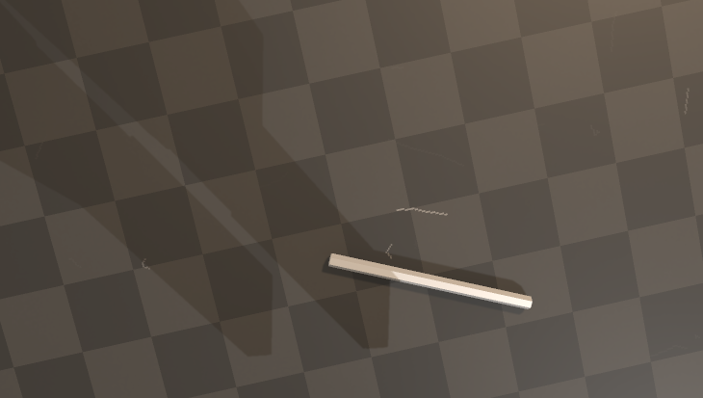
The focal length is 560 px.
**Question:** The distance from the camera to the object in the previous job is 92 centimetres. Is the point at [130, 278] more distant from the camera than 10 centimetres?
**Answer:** yep

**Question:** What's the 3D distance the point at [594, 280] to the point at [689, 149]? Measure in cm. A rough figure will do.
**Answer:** approximately 4 centimetres

